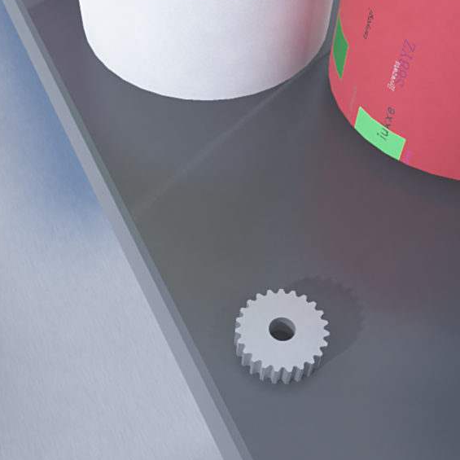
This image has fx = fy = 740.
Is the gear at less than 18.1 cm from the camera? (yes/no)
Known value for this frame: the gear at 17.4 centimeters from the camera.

Yes

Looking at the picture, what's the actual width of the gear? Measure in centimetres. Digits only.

2.2

